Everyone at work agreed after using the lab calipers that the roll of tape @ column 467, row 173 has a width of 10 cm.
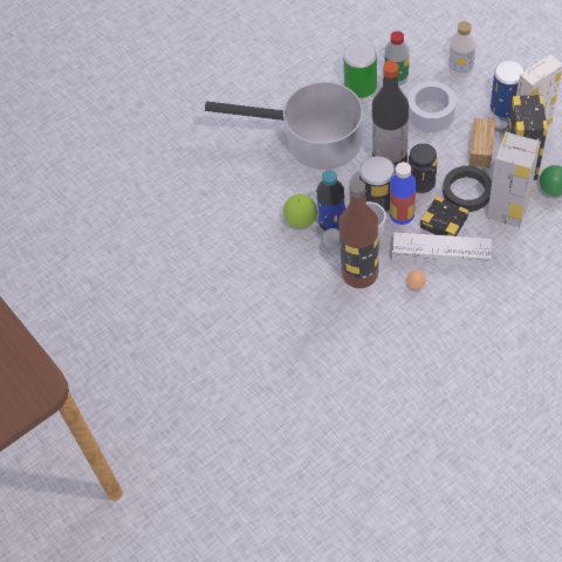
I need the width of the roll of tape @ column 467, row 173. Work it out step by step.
Physical size ≈ 10.0 cm (as stated)
Answer: 10.0 cm
